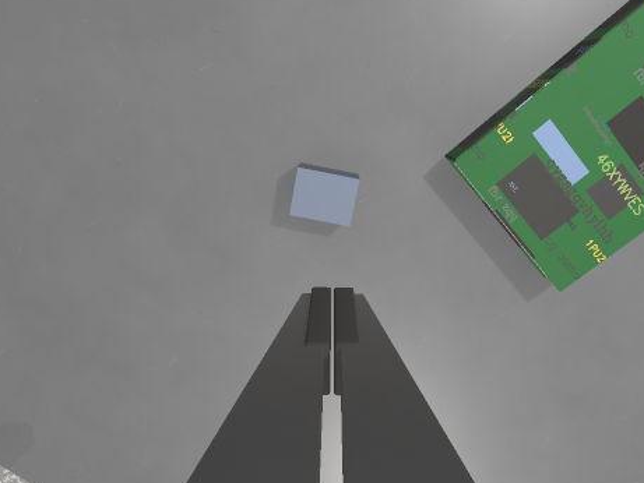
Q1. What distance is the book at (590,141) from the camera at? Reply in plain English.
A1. Along the camera's viewing axis, the book at (590,141) is 361 mm out.

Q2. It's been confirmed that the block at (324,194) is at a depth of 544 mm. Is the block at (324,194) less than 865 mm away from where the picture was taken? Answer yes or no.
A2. Yes

